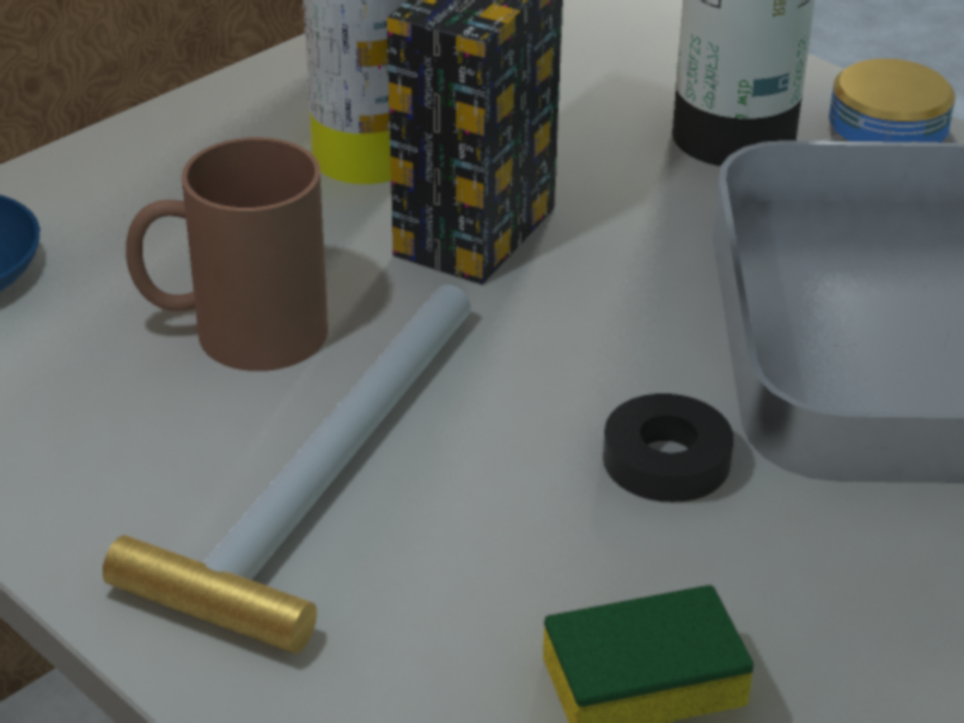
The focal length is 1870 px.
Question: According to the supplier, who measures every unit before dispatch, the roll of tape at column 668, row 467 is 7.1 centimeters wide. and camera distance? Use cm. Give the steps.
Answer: Physical size = 7.1 cm (as stated)
Endpoints: (603, 448), (732, 448)
Size in pixels = 732 - 603 = 129 px
Distance from the camera = focal length · physical size / size in pixels = 1870 · 7.1 / 129 = 102.9 cm
